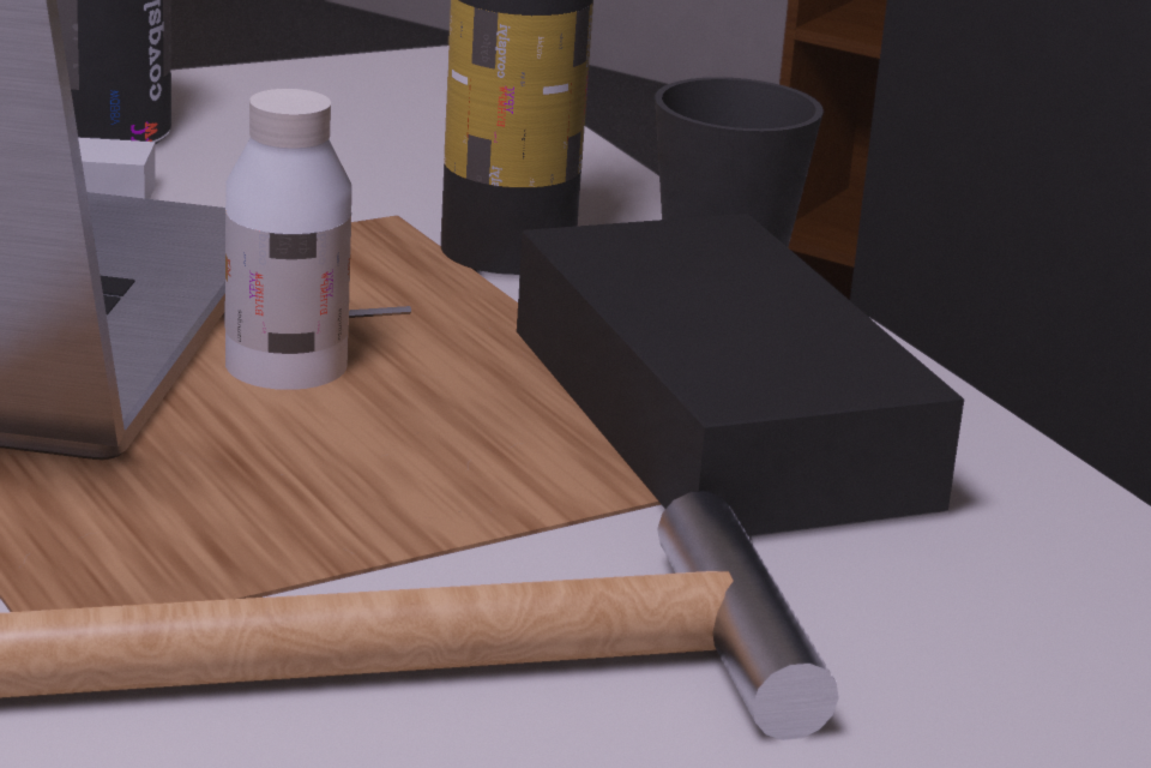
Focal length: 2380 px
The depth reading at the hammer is 72 cm.
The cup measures 6 cm across.
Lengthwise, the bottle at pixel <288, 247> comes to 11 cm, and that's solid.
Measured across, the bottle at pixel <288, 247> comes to 5 cm.
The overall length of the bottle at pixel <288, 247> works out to 11 cm.
